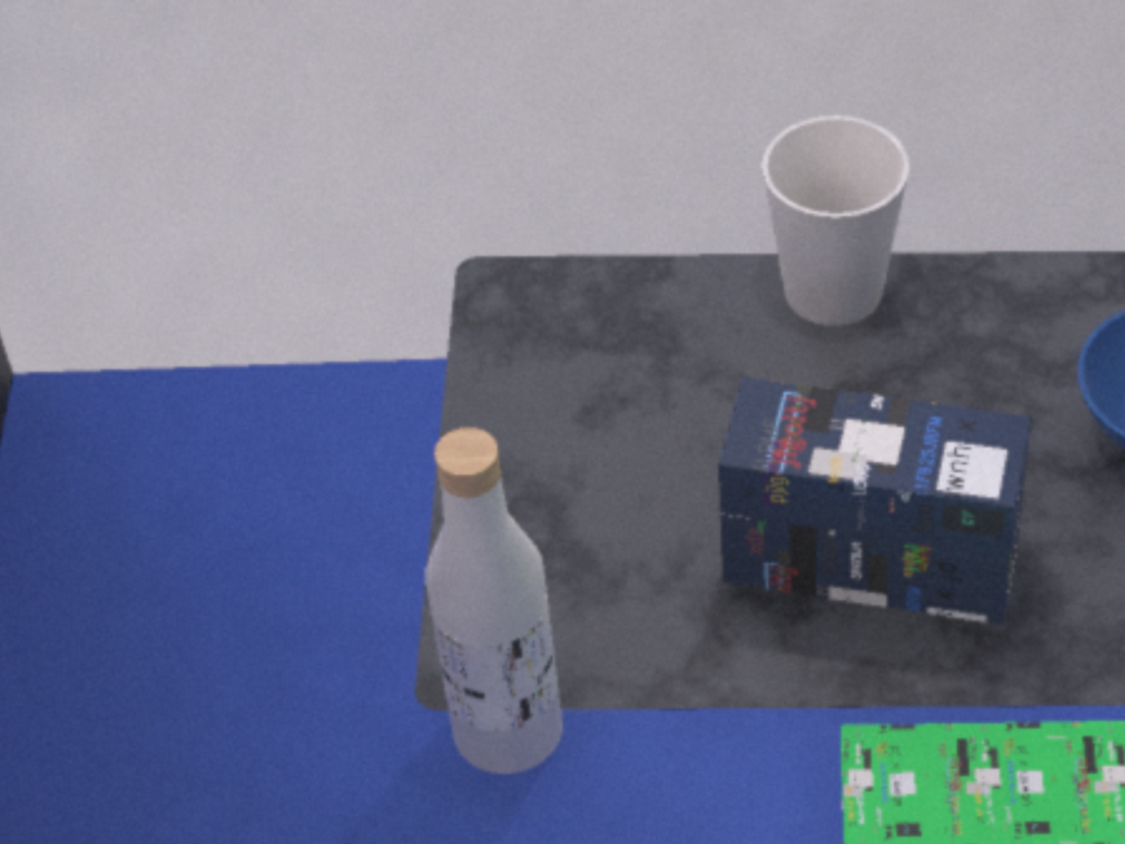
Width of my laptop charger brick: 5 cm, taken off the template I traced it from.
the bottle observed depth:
131 cm
